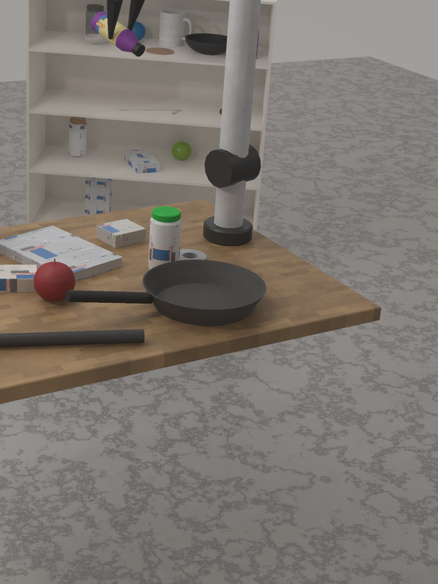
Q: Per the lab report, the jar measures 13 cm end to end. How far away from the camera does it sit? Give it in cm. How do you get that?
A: True size = 13.0 cm (as stated)
Endpoints: (164, 263), (166, 206)
Size in the image = sqrt((166 - 164)**2 + (263 - 206)**2) = 57 px
Focal length ~ 1130 px
Distance from the camera = focal length * true size / size in the image = 1130 * 13.0 / 57 = 257.7 cm
